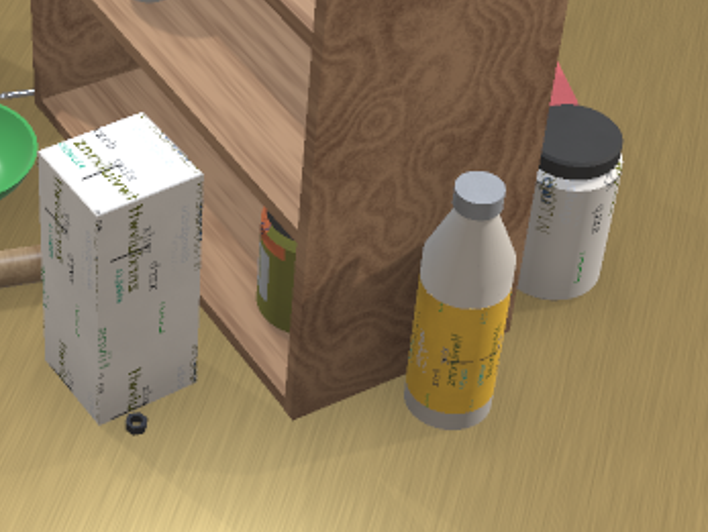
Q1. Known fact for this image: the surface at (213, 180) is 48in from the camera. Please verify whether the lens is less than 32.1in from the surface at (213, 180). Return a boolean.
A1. false

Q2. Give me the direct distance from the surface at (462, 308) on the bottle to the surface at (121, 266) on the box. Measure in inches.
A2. 6.7in

